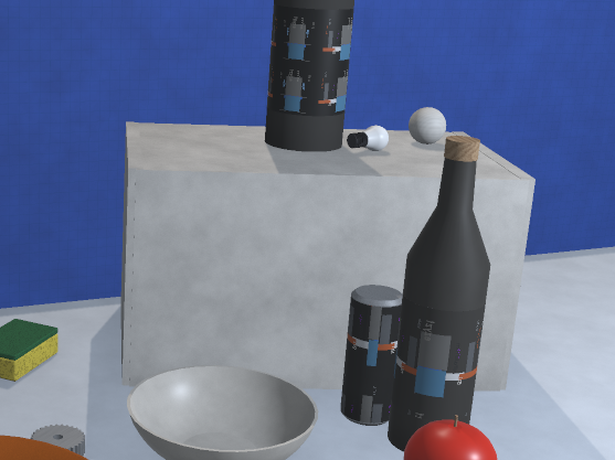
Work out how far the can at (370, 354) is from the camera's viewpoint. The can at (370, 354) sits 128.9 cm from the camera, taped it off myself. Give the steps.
Distance = 128.9 cm (given)
No estimate is needed, so the answer is 128.9 cm.
